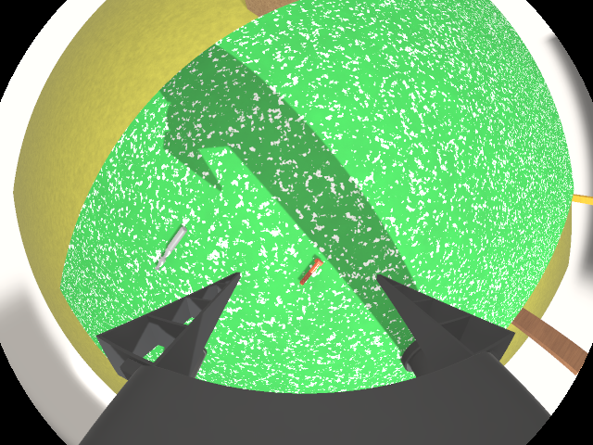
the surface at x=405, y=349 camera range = 26.9 cm
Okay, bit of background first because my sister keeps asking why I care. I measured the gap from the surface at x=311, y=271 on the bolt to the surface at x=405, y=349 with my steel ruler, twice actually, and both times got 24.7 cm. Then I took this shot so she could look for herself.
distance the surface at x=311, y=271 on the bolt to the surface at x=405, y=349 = 24.7 cm
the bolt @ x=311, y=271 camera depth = 23.4 cm
